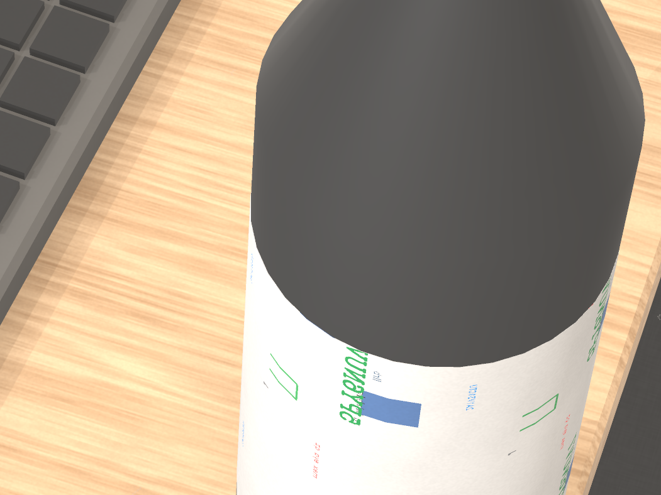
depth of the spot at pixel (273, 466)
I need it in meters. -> 0.67 metres
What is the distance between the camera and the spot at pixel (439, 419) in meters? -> 0.63 metres
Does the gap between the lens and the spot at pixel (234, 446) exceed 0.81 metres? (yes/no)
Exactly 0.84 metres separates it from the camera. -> yes
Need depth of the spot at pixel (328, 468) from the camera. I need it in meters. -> 0.71 metres
